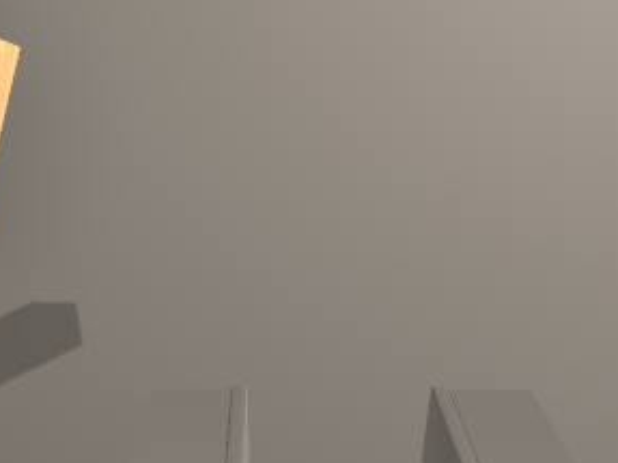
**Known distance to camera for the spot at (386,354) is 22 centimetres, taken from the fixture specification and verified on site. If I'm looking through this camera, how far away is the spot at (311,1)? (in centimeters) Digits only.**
16.9

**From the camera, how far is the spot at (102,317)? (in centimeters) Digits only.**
20.6

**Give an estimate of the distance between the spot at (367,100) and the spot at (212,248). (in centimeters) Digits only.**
6.7

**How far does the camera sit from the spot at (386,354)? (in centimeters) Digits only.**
22

